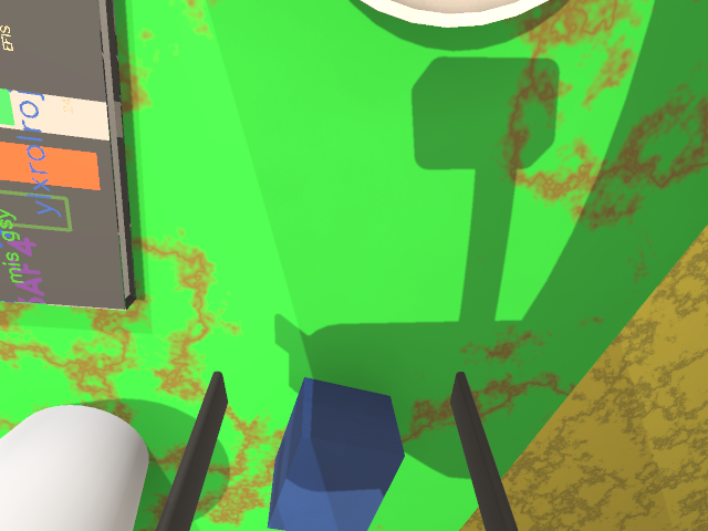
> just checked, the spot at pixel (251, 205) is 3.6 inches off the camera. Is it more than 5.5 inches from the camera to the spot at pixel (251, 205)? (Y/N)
N
